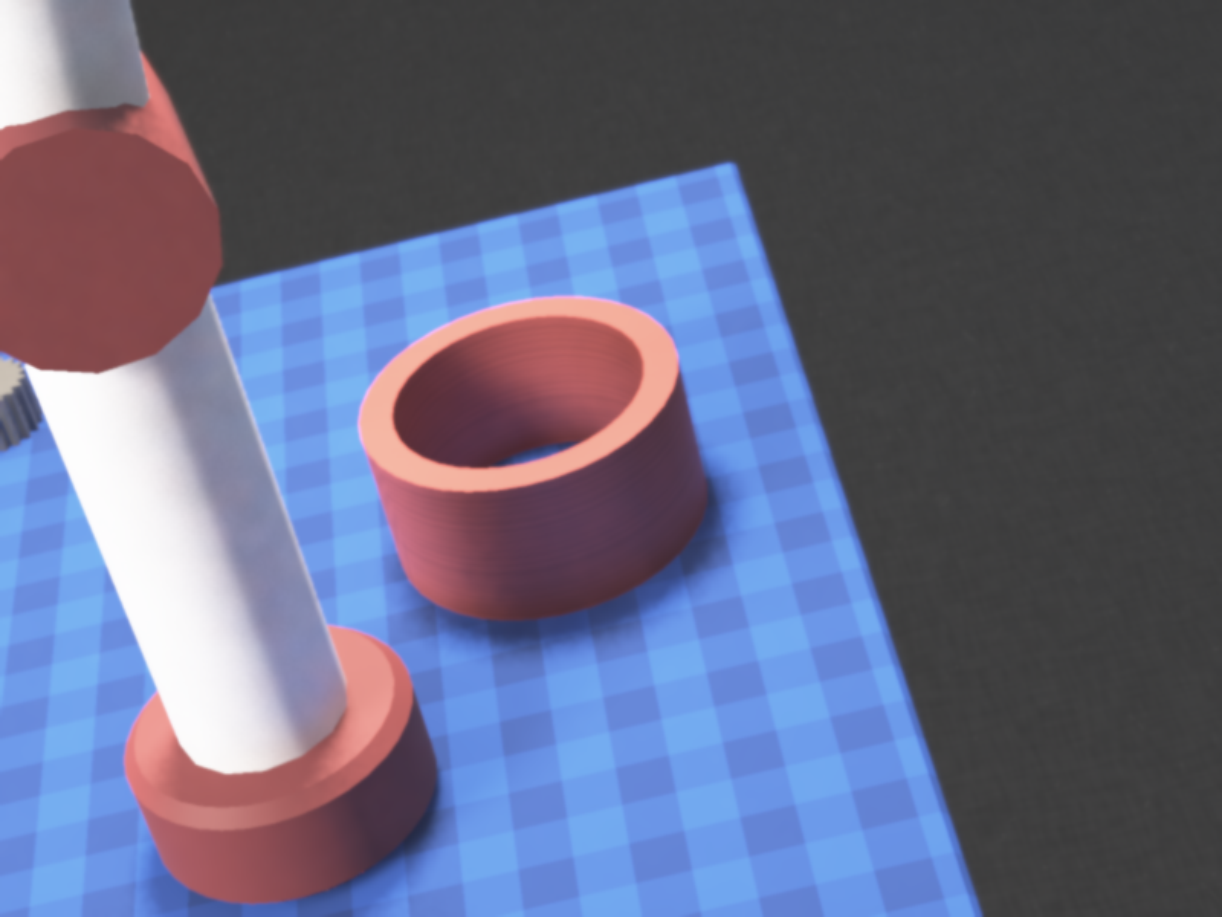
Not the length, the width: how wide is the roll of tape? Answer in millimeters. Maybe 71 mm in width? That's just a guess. 93 mm
